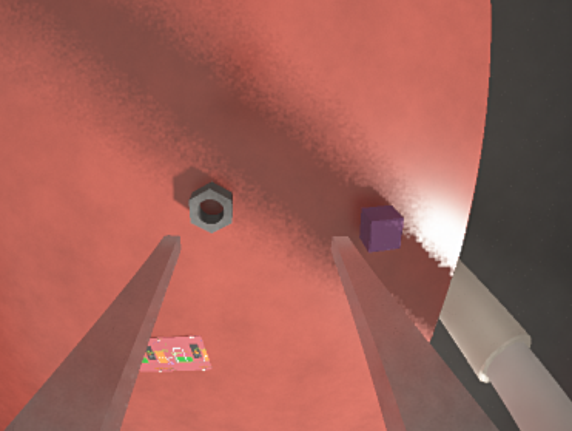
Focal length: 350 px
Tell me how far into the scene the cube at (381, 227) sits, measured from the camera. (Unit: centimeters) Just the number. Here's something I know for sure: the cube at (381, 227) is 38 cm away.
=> 38
